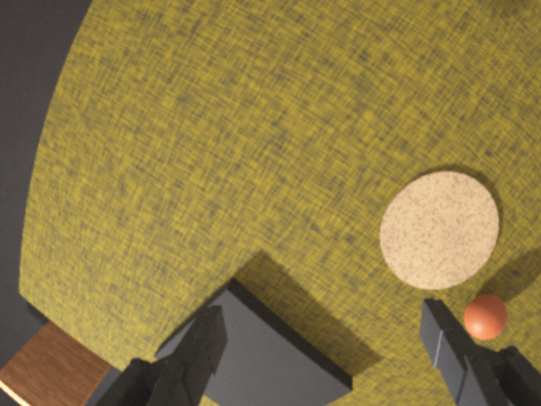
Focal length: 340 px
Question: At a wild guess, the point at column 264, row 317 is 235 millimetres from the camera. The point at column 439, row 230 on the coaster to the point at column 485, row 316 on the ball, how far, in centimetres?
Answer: 8.2

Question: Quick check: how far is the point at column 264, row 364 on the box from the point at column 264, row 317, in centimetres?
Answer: 5.1

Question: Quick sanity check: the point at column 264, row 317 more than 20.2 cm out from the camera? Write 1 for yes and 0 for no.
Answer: 1

